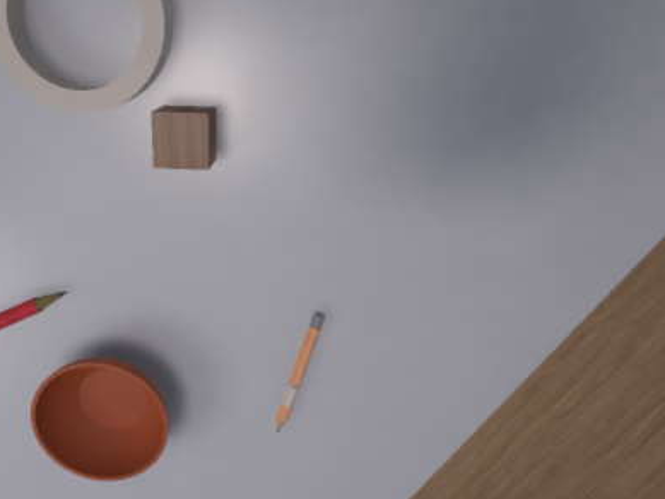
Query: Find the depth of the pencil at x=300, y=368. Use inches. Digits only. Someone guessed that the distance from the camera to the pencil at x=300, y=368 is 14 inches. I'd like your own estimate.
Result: 17.2
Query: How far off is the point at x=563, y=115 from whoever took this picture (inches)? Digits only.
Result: 15.5
